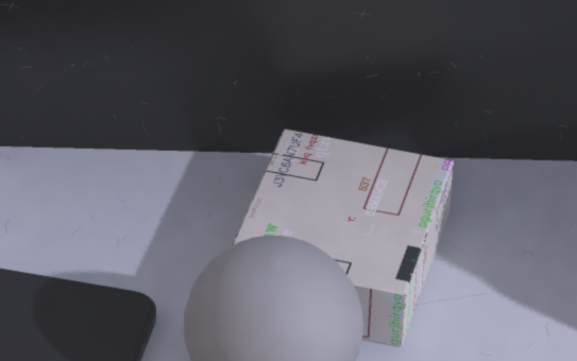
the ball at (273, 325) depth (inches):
37.7
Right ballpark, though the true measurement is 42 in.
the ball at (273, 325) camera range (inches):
42
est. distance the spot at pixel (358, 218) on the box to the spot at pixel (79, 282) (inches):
4.9
